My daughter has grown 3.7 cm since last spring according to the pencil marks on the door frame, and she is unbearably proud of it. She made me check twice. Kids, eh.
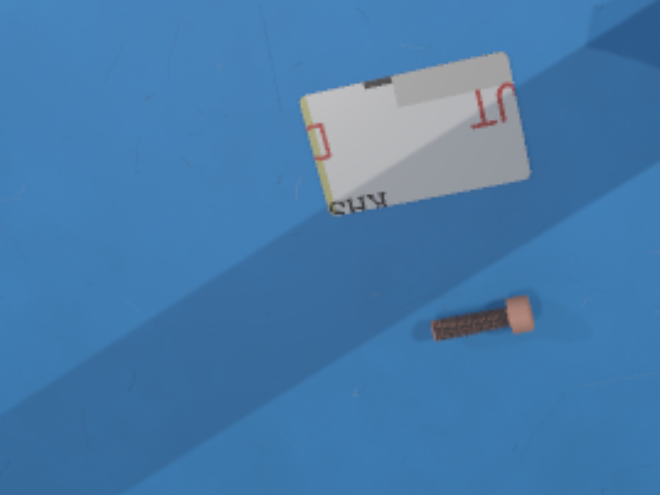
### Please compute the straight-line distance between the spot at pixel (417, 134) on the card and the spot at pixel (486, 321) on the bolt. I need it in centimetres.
8.6

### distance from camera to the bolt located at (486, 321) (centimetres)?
40.1

